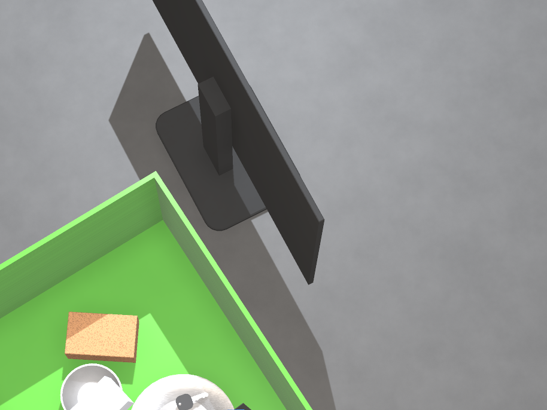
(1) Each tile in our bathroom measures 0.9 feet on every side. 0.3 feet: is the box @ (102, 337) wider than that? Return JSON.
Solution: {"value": false}
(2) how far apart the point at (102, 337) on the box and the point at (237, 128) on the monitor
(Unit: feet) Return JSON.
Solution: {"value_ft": 1.3}
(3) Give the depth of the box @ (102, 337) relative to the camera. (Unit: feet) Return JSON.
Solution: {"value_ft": 7.1}
